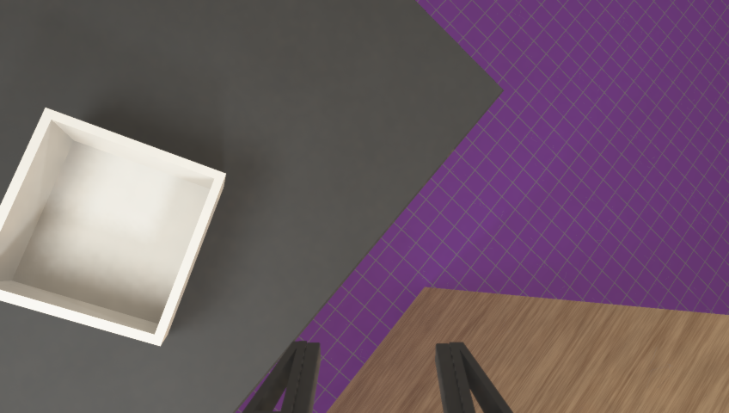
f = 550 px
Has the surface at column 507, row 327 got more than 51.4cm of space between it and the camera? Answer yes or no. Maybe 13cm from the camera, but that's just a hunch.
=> Yes.
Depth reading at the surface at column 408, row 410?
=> 99.8cm.
